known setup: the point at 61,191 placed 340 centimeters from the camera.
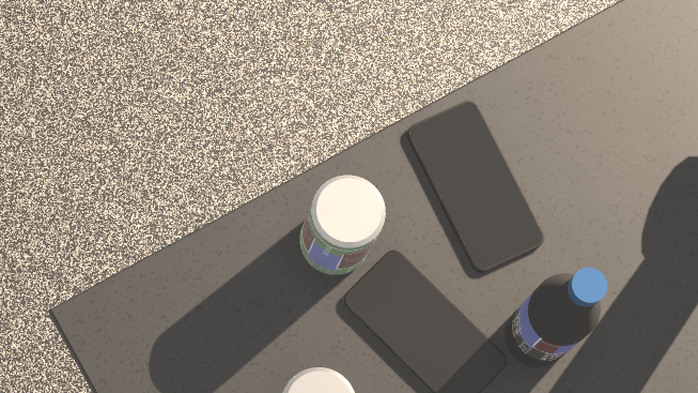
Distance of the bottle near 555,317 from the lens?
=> 218 centimeters
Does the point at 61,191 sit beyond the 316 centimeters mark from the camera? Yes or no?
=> yes
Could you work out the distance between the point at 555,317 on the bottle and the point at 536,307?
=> 3 centimeters
